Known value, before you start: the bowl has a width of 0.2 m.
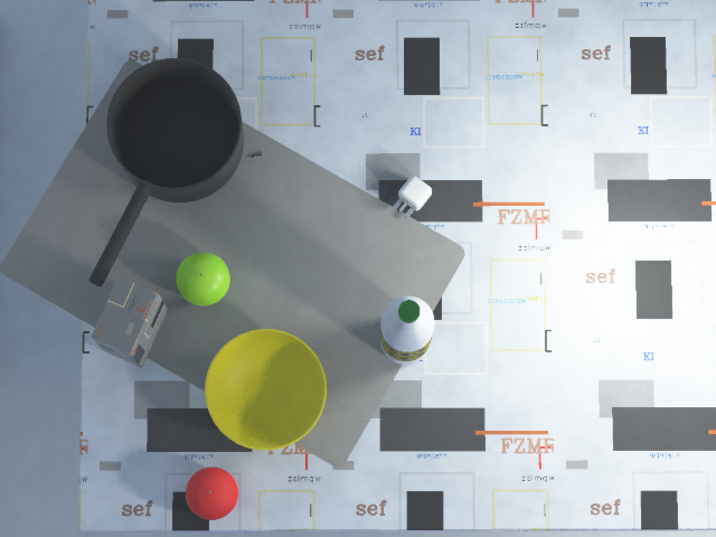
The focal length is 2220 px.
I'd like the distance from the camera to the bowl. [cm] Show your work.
Physical size ≈ 20.0 cm (as stated)
Edges: (223, 347), (308, 431)
Size in pixels = √((308 − 223)² + (431 − 347)²) = 120 px
Distance = focal length × physical size / size in pixels = 2220 × 20.0 / 120 = 370.0 cm
